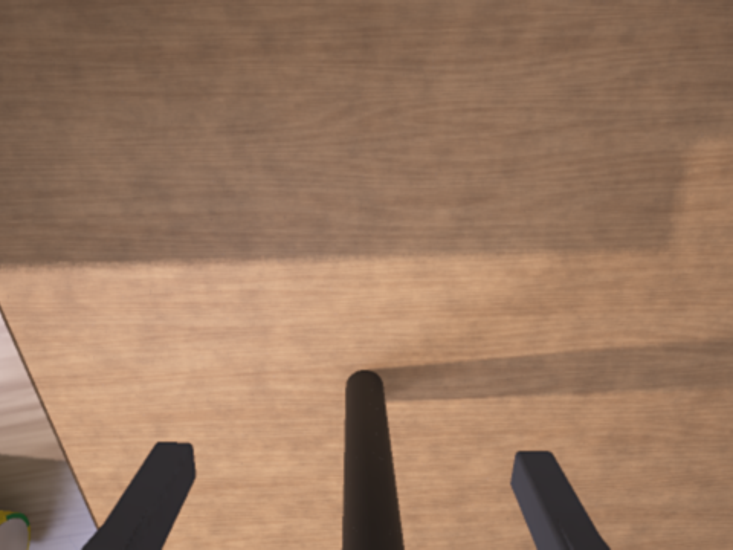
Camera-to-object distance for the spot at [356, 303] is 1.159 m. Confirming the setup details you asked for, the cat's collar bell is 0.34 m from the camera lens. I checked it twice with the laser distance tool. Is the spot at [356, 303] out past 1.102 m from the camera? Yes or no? Yes
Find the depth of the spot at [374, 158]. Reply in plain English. 1.054 m.
